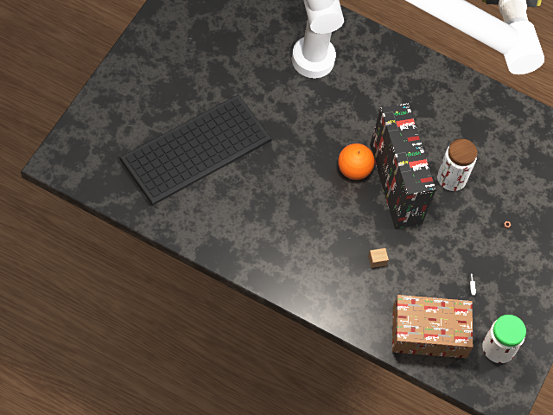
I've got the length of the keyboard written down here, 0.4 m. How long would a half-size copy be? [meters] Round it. 0.2 m
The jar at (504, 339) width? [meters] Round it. 0.1 m
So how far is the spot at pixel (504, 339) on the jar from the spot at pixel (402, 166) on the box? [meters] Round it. 0.5 m
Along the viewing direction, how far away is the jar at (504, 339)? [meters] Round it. 3.6 m
